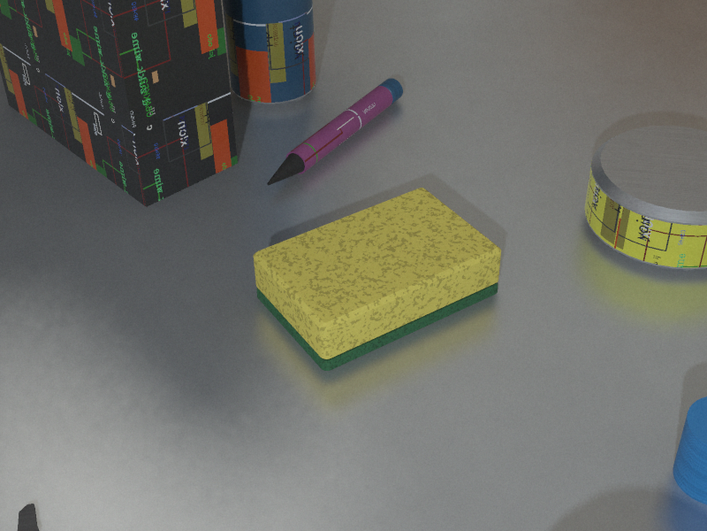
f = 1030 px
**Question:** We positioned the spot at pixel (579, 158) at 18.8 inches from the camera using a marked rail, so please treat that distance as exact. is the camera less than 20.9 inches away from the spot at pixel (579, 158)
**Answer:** yes

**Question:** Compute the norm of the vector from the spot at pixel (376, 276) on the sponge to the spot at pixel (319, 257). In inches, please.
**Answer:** 1

